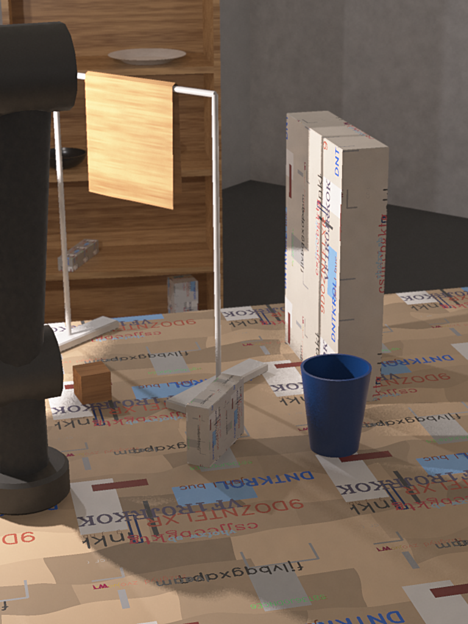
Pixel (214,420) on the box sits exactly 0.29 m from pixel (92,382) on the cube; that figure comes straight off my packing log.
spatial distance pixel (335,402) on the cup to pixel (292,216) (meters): 0.46
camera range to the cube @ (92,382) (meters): 1.99
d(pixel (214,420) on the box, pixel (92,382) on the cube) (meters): 0.29
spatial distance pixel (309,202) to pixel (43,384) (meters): 0.61
